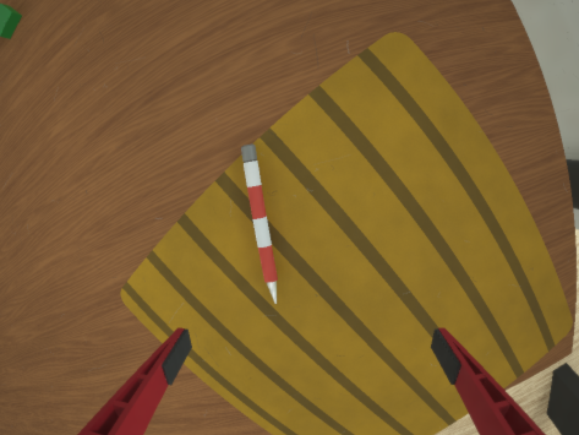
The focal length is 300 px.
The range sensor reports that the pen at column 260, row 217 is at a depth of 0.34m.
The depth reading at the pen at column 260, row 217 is 0.34m.
